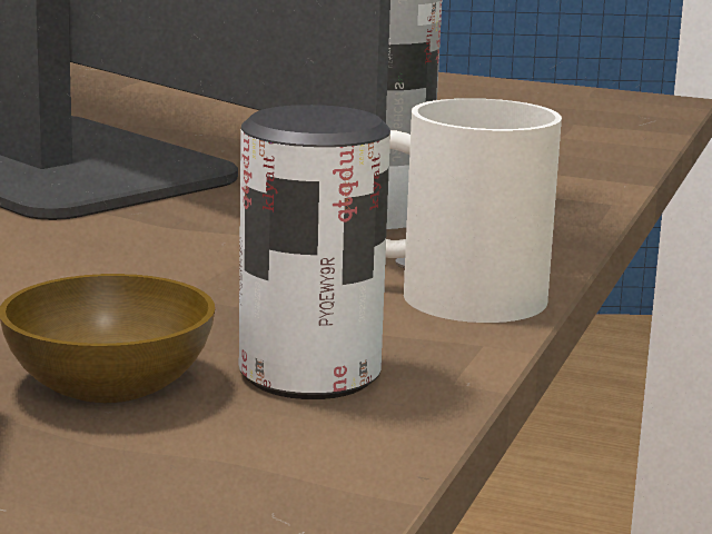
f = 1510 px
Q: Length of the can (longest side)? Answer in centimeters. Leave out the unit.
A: 13.3
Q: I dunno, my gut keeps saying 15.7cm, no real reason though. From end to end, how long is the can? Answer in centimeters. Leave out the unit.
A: 13.3
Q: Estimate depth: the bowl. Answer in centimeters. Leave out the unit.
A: 71.5
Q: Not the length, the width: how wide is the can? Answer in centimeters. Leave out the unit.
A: 6.4
